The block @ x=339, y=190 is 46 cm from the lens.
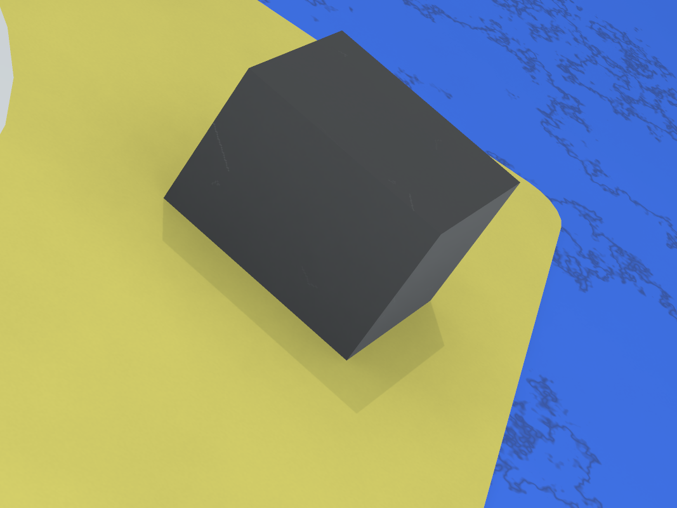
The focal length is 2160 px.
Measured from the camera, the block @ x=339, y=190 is 46 cm away.
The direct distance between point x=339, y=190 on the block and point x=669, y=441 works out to 11.8 cm.
